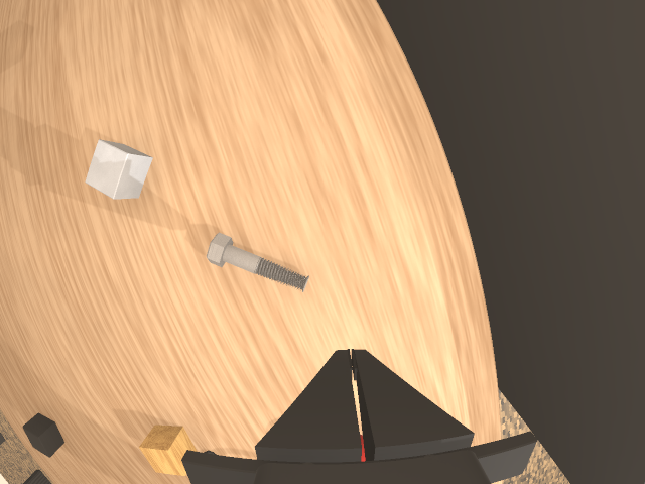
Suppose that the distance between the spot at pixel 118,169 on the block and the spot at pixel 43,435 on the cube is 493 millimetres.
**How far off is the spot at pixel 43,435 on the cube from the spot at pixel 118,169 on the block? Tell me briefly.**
Straight line: 493 millimetres.

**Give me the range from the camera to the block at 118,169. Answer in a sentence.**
The depth is 221 millimetres.

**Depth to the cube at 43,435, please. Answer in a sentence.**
The depth is 294 millimetres.

